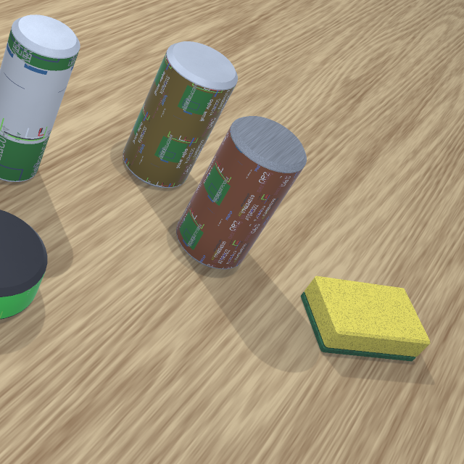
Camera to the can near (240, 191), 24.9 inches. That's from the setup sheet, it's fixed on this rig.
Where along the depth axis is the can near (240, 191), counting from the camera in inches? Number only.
24.9
